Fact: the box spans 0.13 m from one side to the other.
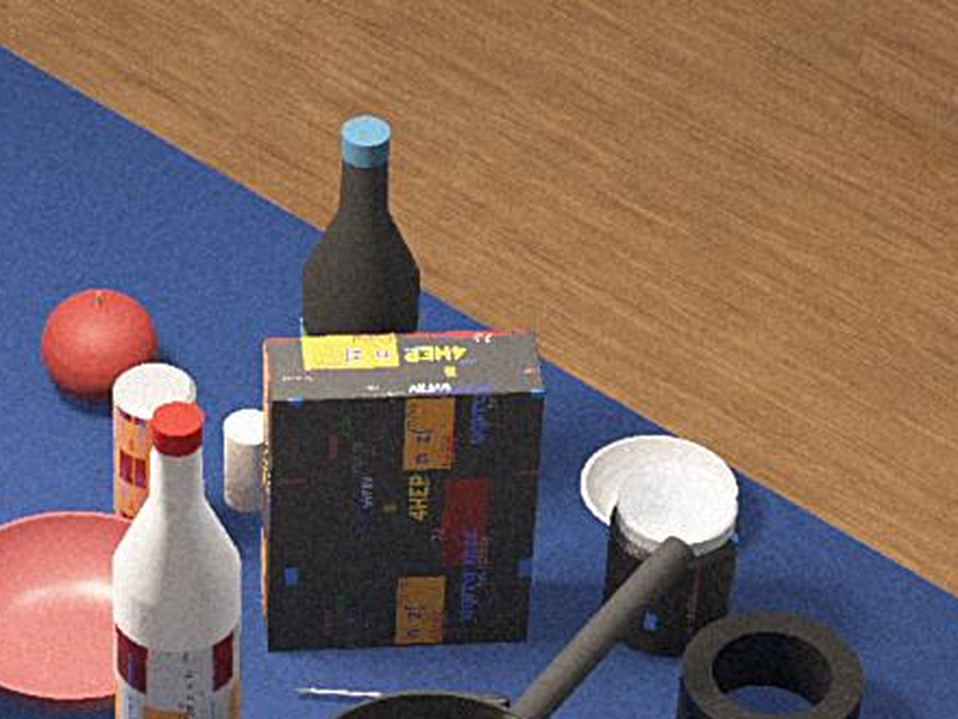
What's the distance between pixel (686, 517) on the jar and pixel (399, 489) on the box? 0.14 m
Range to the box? 2.1 m
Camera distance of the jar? 2.12 m
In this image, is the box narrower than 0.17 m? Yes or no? Yes
